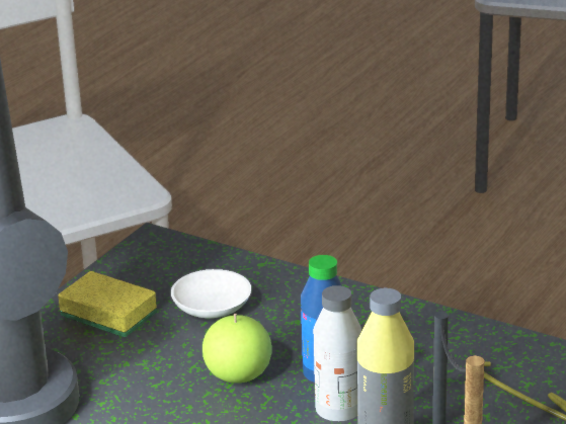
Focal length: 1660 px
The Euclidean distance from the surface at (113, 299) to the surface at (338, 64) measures 2.56m.
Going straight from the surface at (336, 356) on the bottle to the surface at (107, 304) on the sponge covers 0.33m.
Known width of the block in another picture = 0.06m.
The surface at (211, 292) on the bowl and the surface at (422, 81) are 2.41m apart.
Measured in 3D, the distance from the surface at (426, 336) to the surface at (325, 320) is 0.22m.
